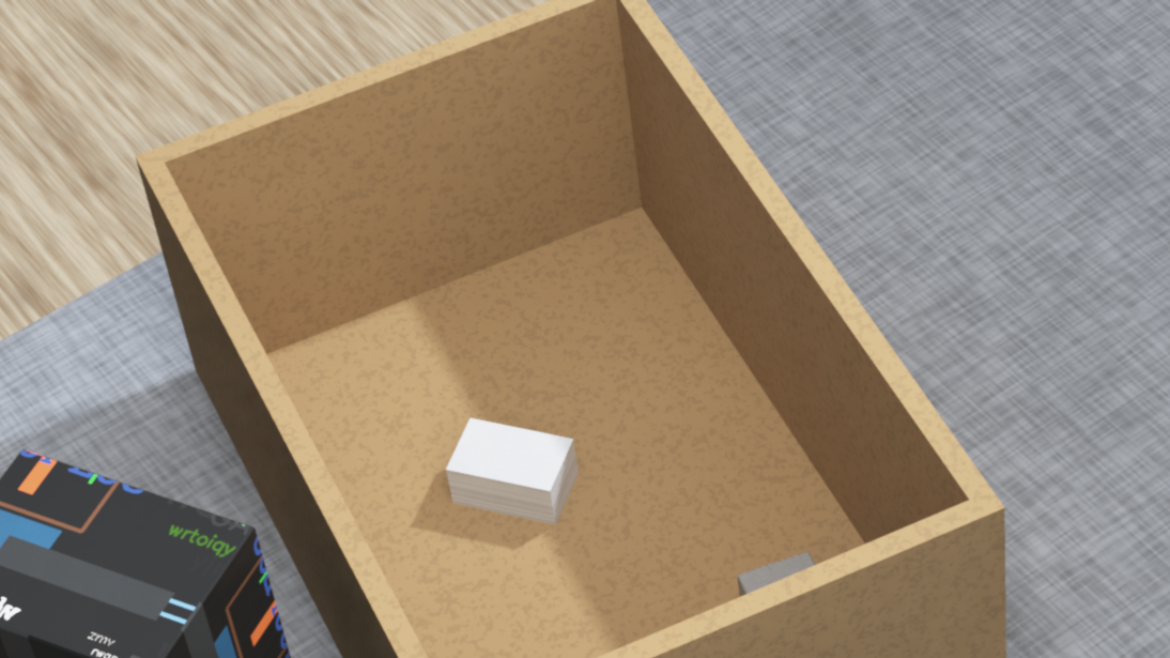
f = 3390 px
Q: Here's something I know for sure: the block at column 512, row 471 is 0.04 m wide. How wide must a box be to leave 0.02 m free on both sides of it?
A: It works out to 0.08 m.
